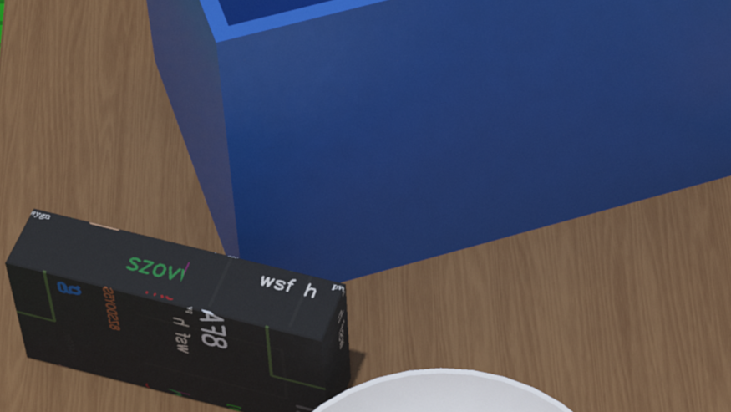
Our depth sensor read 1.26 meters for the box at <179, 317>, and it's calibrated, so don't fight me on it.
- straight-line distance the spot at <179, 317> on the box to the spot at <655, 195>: 0.31 meters
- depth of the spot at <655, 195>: 1.4 meters
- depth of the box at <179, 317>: 1.26 meters
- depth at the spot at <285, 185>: 1.29 meters
